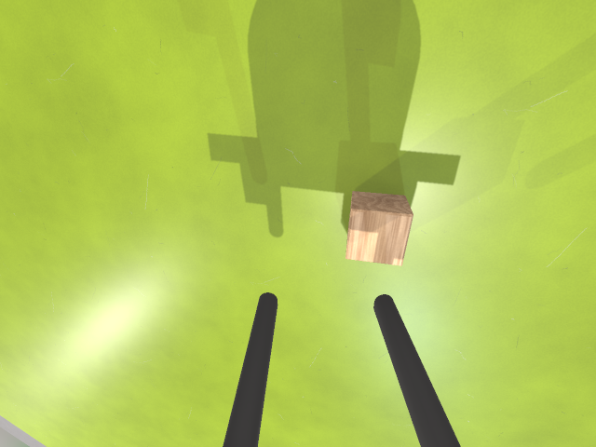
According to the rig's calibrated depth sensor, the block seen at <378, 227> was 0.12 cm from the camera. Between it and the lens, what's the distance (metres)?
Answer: About 0.122 m, going by the photo. Is 0.12 cm a typo?
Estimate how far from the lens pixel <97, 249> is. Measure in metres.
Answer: 0.201 m
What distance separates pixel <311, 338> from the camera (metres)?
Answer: 0.196 m
